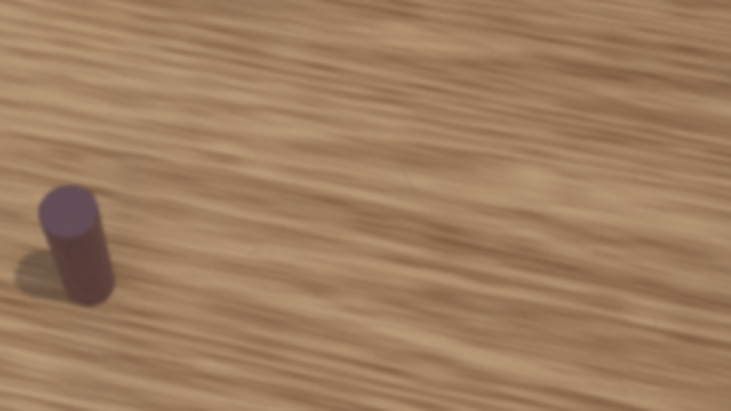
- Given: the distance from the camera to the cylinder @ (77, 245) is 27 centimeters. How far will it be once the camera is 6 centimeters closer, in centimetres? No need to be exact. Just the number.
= 21
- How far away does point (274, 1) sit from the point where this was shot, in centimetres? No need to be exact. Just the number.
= 39
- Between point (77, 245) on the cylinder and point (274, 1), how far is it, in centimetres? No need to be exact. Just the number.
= 16
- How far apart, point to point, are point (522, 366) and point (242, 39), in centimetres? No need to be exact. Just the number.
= 17
